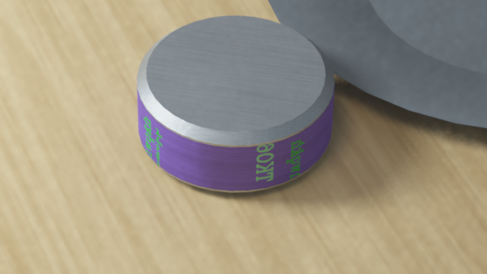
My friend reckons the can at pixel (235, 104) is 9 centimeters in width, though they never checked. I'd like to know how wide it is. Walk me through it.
Depth ≈ 84.3 cm
Opposite edges: (137, 104), (333, 104)
Size in the image = 333 - 137 = 196 px
Focal length ≈ 1980 px
Physical size = depth × size in the image / focal length = 84.3 × 196 / 1980 = 8.3 cm
